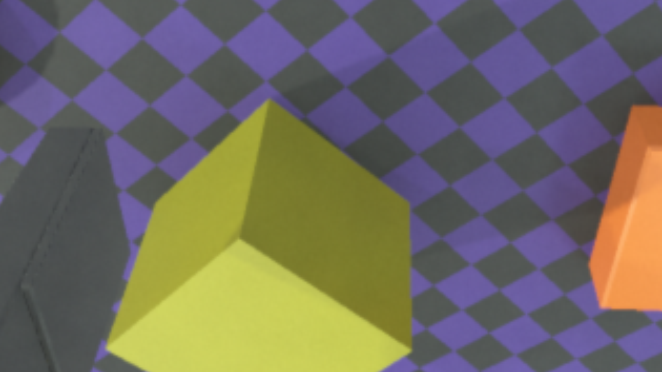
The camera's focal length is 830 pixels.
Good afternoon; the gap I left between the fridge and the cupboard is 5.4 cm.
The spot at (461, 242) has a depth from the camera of 19 cm.
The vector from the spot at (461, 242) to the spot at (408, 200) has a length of 2 cm.
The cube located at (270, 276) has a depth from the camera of 14 cm.
